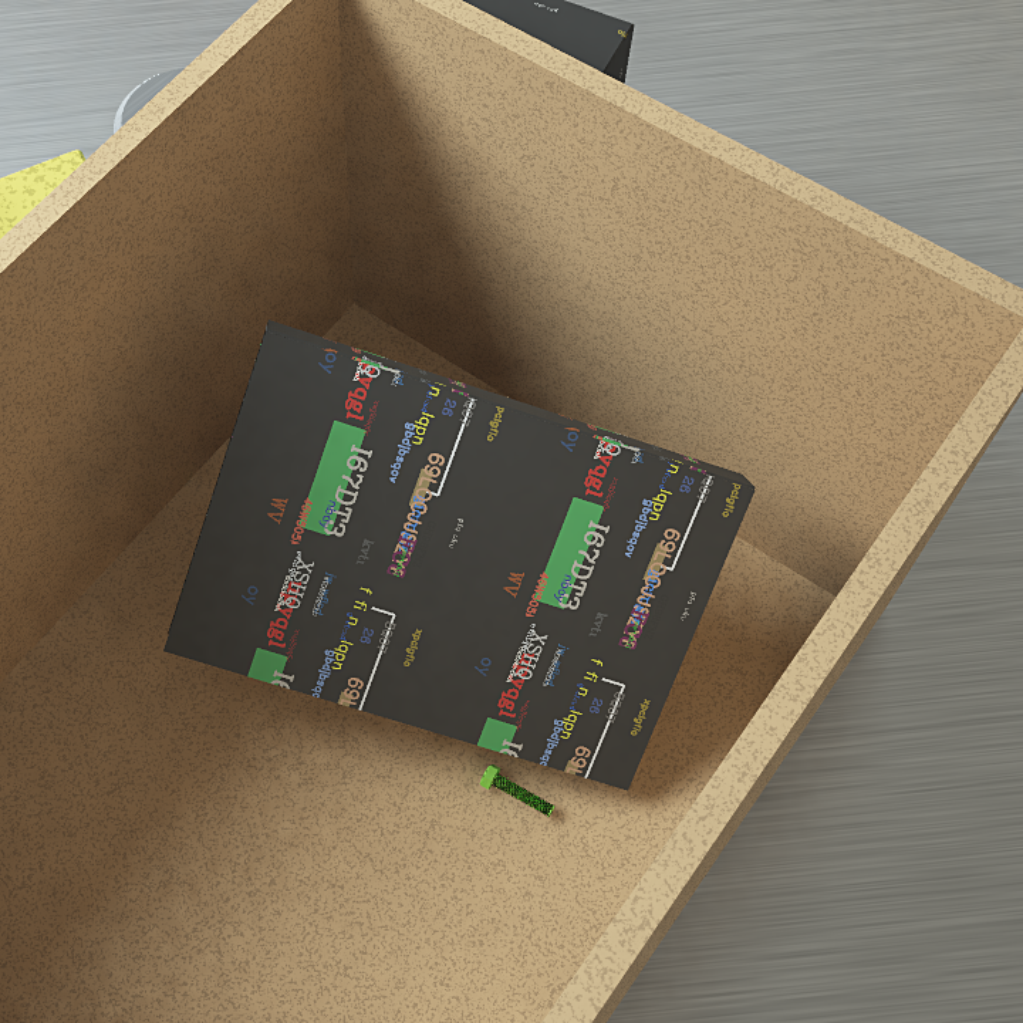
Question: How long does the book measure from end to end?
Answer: approx. 19.8 cm

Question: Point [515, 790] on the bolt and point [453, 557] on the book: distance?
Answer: approx. 10.9 cm

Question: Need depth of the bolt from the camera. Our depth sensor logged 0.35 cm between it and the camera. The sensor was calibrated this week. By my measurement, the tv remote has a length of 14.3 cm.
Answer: I think there's been a mix-up: it looks like 64.3 cm, not 0.35 cm.

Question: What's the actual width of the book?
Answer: approx. 13.8 cm

